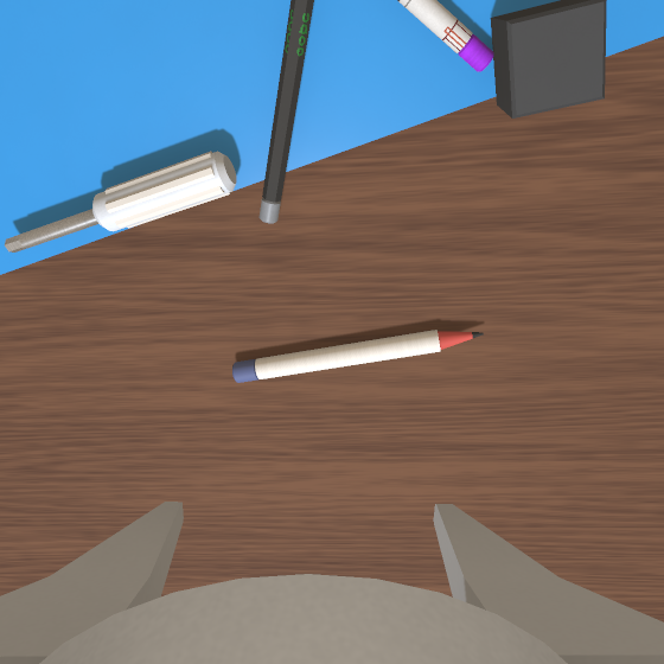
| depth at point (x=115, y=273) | 314 millimetres |
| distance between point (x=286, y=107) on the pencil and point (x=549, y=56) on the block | 112 millimetres |
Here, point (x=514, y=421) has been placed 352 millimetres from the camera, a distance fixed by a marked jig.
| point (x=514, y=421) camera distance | 352 millimetres |
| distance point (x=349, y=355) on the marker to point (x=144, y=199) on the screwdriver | 137 millimetres |
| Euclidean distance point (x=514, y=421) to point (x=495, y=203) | 145 millimetres |
